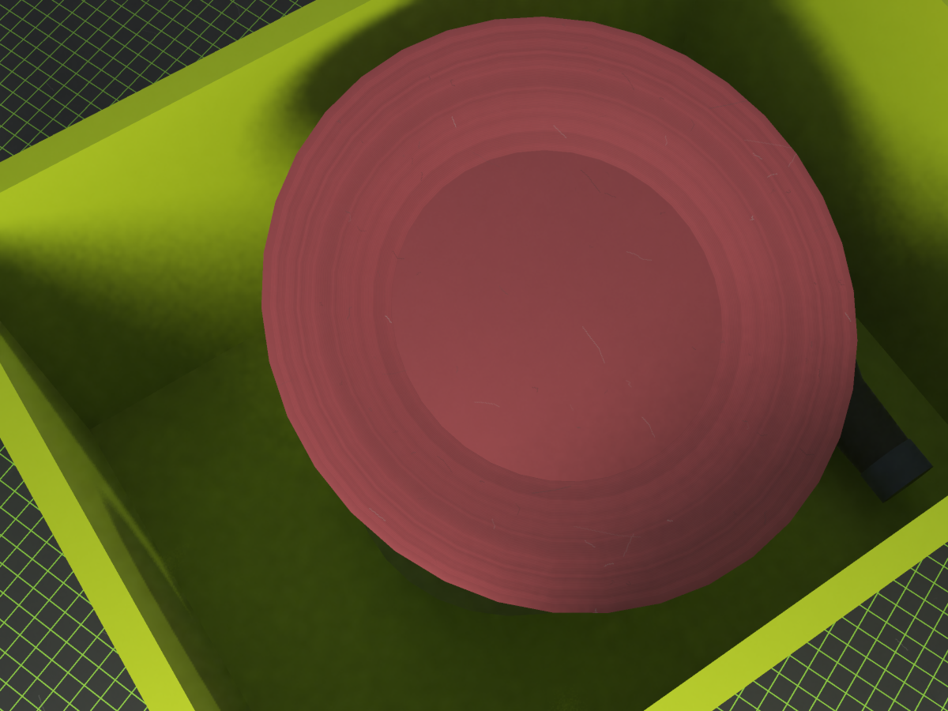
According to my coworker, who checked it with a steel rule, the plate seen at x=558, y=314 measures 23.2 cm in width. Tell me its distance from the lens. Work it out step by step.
Physical size = 23.2 cm (as stated)
Endpoints: (341, 97), (777, 533)
Size in the image = sqrt((777 - 341)^2 + (533 - 97)^2) = 617 px
Focal length ≈ 1250 px
Distance from the camera = focal length * physical size / size in the image = 1250 * 23.2 / 617 = 47.0 cm
